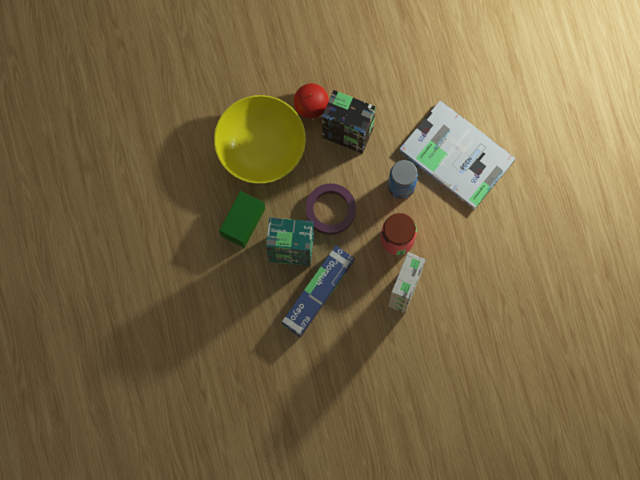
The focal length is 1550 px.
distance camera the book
Around 11.1 feet
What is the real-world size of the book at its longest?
Around 0.7 feet
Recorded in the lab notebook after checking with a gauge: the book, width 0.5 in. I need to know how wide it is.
It looks closer to 0.5 feet, so I'd double-check that 0.5 in.
